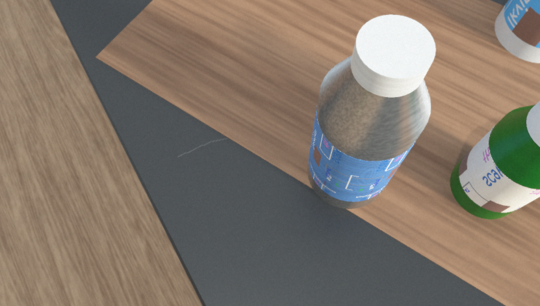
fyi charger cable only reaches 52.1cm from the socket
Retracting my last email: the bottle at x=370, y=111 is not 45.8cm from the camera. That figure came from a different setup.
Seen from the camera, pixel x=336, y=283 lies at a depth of 24.9cm.
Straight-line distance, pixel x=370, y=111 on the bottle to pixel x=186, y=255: 14.7cm.
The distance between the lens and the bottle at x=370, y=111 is 17.5cm.
